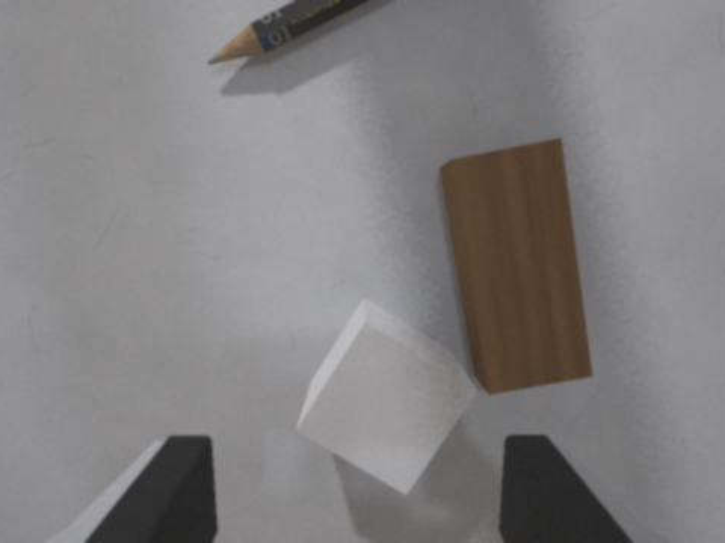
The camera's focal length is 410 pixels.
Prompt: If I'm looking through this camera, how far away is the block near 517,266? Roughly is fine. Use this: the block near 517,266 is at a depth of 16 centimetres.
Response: 16 centimetres.

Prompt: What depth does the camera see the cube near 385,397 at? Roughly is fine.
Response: 14 centimetres.

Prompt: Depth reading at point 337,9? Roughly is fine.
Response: 16 centimetres.

